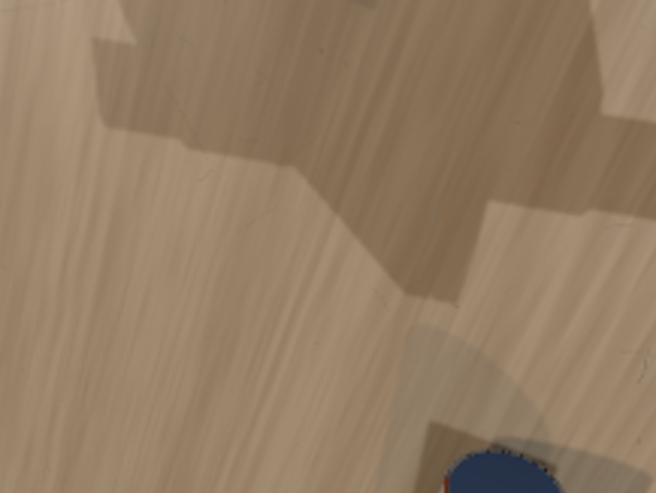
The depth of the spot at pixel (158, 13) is 20 centimeters.
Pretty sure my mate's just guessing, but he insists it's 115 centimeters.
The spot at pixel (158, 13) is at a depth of 20 centimeters.
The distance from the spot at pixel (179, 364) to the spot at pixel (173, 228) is 4 centimeters.
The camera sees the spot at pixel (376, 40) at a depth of 18 centimeters.
